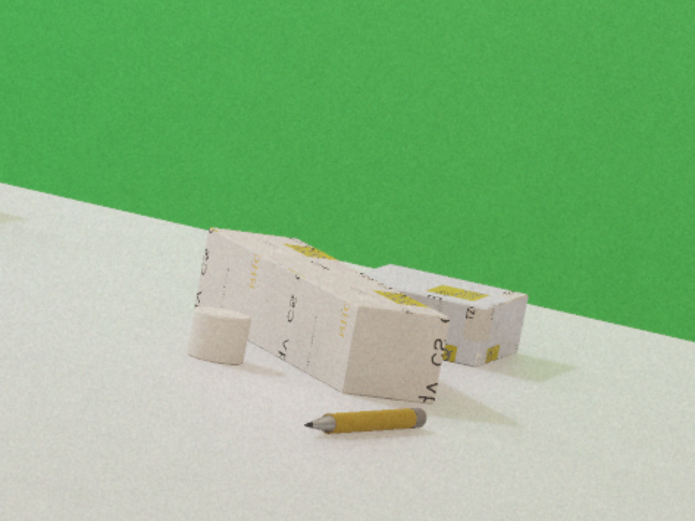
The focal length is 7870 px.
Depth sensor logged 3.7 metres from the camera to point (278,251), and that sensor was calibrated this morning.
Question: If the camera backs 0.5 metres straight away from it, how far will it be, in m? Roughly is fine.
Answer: 4.2

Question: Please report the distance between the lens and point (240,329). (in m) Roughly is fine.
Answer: 3.6

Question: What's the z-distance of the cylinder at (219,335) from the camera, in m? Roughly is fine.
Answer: 3.6

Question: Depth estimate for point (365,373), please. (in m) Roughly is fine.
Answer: 3.6

